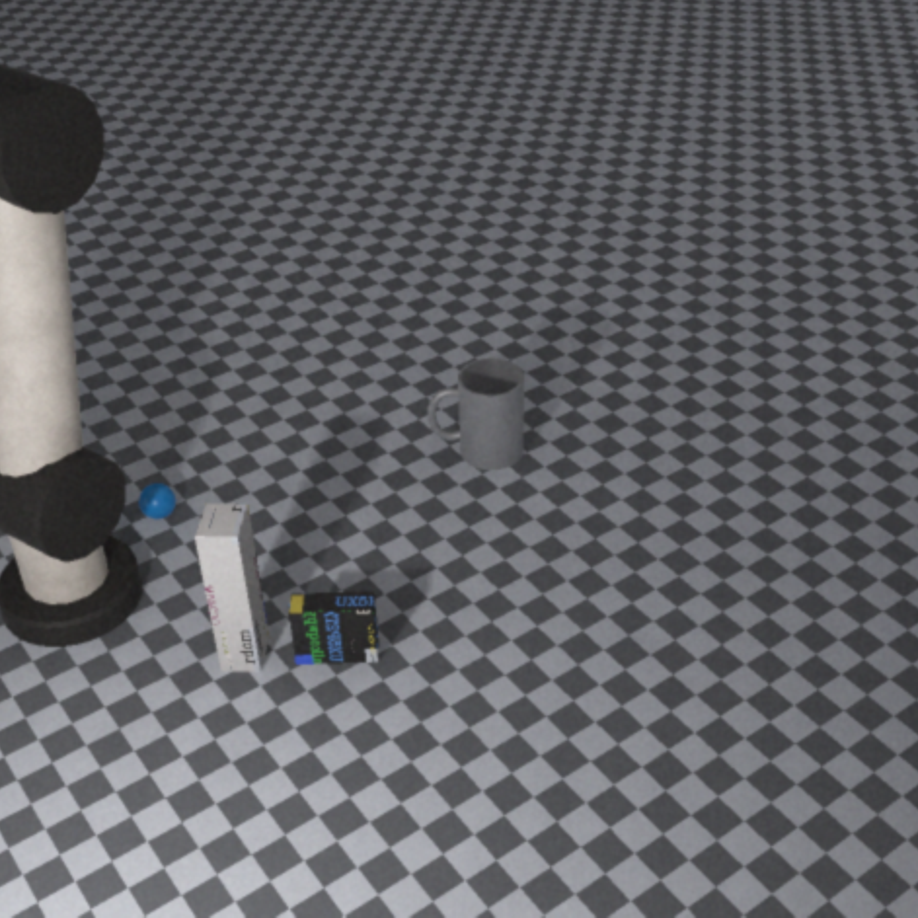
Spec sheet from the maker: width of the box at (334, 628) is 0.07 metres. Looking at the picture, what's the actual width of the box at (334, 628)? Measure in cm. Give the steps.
Physical size ~ 7.0 cm (from the question)
So the width is 7.0 cm.
